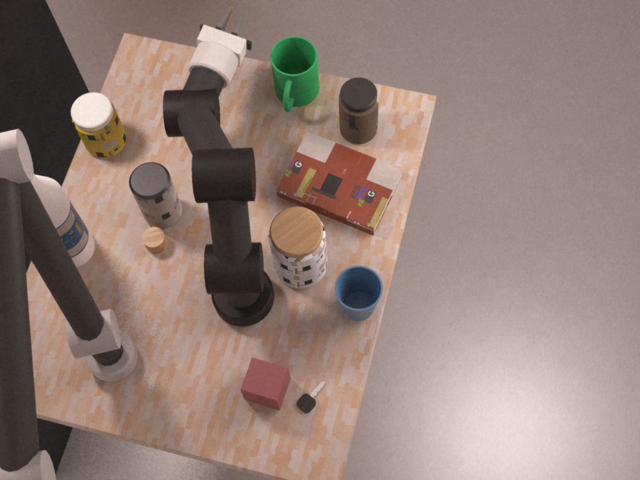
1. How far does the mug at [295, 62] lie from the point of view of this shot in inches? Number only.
67
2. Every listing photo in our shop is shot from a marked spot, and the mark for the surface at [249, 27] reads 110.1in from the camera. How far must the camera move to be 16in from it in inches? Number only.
94.1
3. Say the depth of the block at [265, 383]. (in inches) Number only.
54.8
